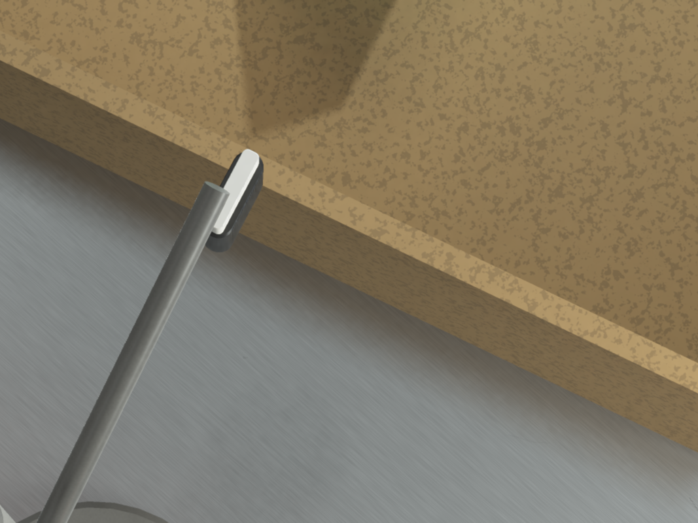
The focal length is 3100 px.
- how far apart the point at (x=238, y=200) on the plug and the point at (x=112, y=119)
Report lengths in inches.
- About 9.3 inches.
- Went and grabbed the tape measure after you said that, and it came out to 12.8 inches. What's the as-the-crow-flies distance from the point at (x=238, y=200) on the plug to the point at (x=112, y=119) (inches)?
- It comes to 12.8 inches.
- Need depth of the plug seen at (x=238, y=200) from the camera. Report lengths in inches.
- Depth: 55.1 inches.
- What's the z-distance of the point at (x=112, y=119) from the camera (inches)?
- It's 67.4 inches away.
